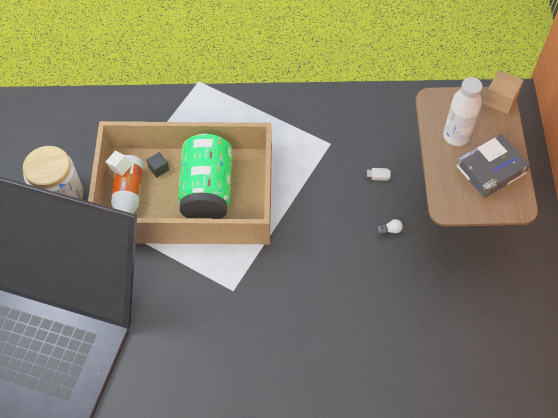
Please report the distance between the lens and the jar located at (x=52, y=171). about 1.4 meters
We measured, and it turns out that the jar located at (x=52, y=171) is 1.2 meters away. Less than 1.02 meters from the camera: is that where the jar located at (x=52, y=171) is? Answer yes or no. no
